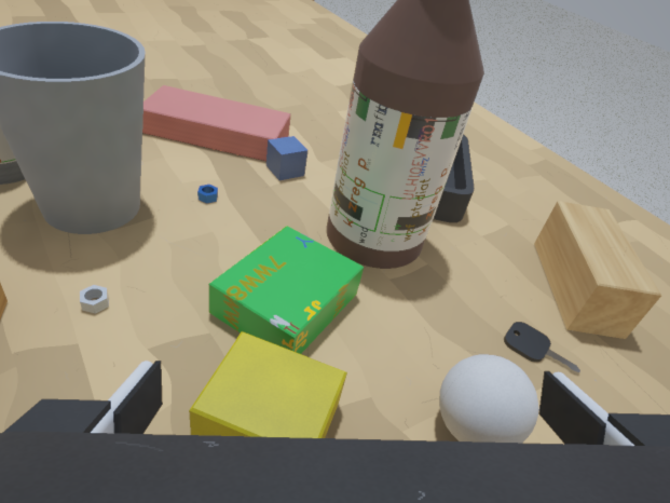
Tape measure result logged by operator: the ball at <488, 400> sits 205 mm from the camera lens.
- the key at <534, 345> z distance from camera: 282 mm
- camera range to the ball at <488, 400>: 205 mm
